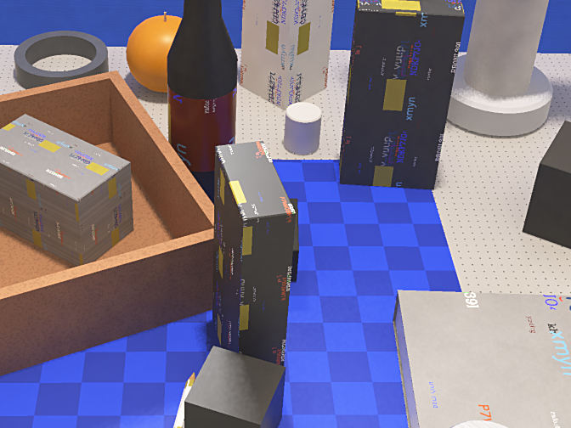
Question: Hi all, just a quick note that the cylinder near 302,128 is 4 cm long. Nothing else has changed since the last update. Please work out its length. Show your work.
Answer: Physical size ~ 4.0 cm (given)
So the length is 4.0 cm.
